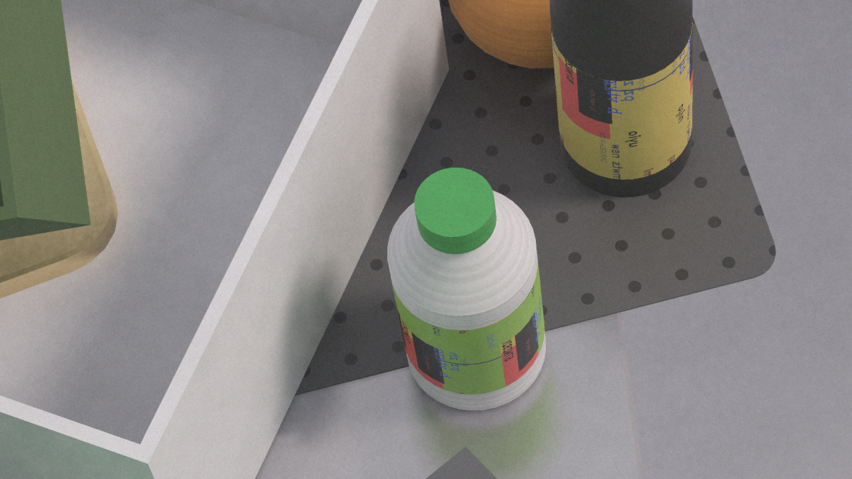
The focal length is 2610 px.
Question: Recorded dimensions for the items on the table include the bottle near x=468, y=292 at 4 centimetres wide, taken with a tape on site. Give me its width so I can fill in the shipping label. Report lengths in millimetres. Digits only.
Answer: 40

